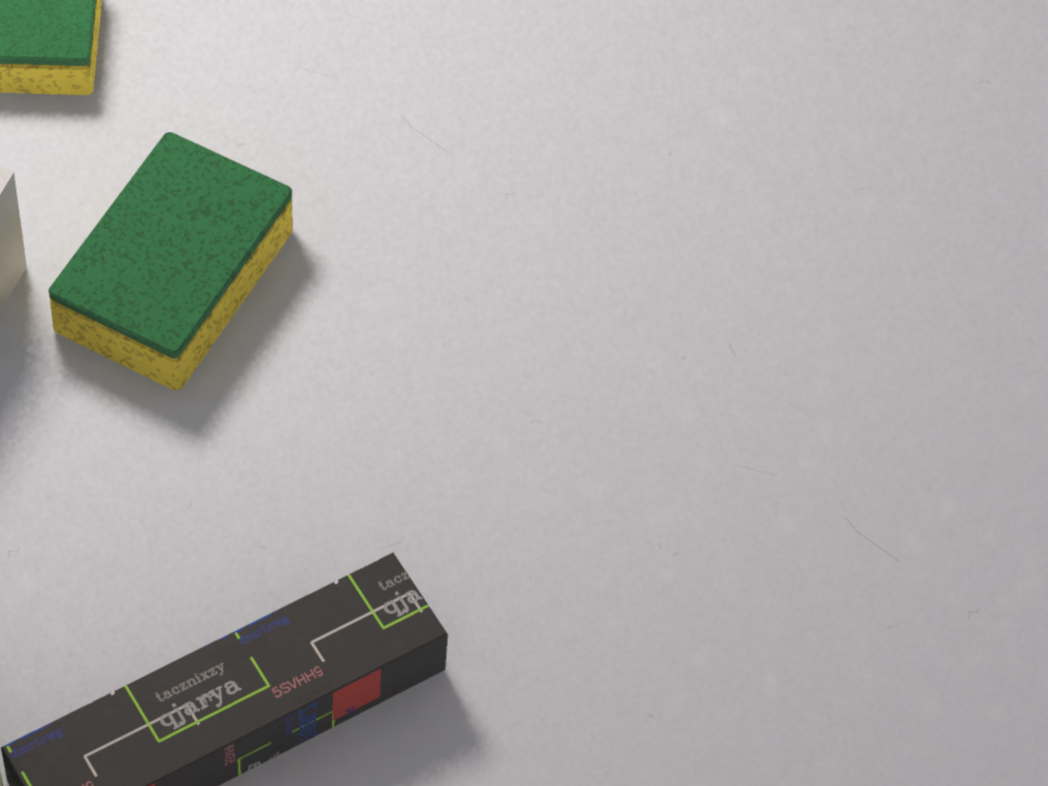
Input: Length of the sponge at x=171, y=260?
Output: ~11 cm.
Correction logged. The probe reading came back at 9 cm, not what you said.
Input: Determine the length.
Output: 9 cm.
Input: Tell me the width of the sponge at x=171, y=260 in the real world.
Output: ~6 cm.
